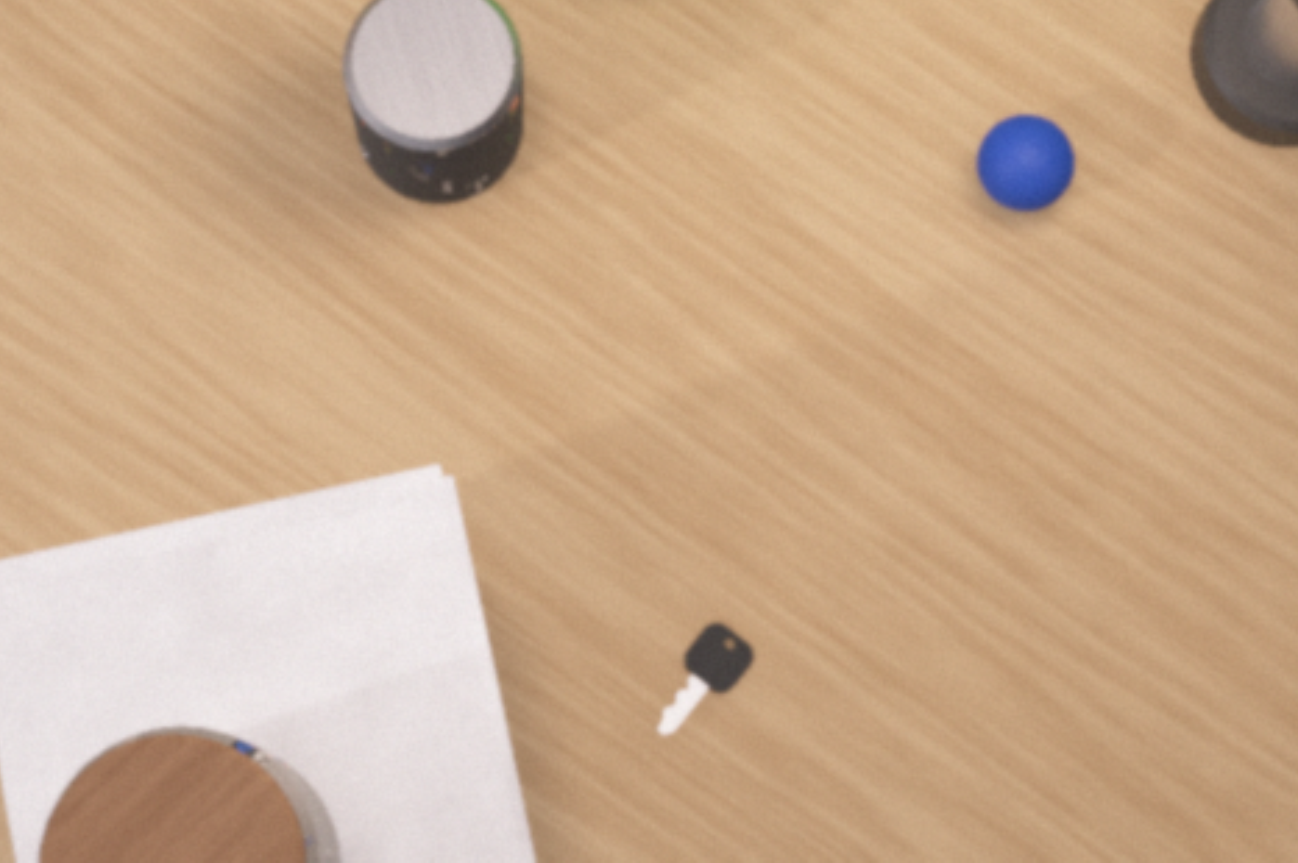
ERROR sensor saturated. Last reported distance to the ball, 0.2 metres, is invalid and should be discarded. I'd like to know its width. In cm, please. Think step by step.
Depth ~ 132.5 cm
Edge pixels: (976, 162), (1073, 162)
Size in the image = 1073 - 976 = 97 px
Focal length ~ 3080 px
Physical size = depth * size in the image / focal length = 132.5 * 97 / 3080 = 4.2 cm
